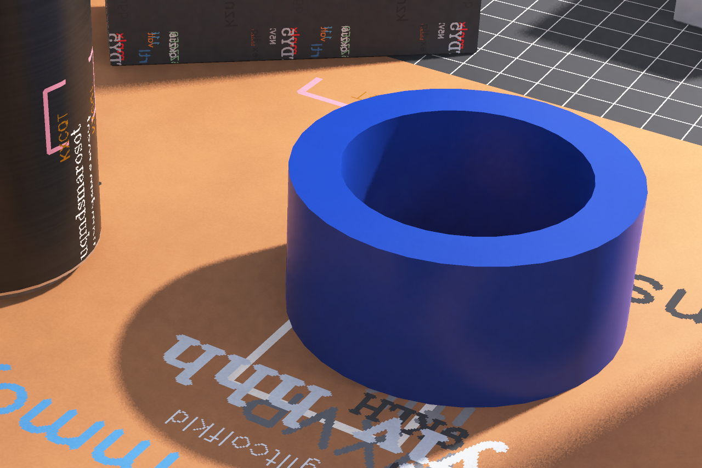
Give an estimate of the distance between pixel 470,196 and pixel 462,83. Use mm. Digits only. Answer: 118
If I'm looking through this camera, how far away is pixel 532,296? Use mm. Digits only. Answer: 452
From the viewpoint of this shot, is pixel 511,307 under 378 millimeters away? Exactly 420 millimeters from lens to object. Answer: No
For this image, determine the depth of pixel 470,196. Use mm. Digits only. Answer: 499
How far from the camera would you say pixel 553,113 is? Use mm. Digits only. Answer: 485
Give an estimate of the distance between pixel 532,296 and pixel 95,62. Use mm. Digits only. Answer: 244
